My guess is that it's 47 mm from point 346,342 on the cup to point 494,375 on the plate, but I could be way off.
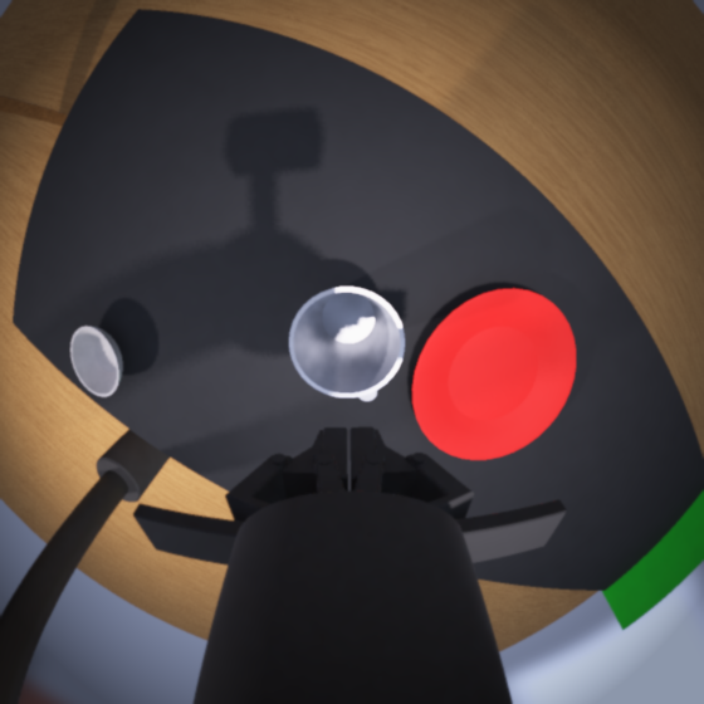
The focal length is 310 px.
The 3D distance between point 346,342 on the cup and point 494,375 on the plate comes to 162 mm.
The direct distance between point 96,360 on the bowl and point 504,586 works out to 2897 mm.
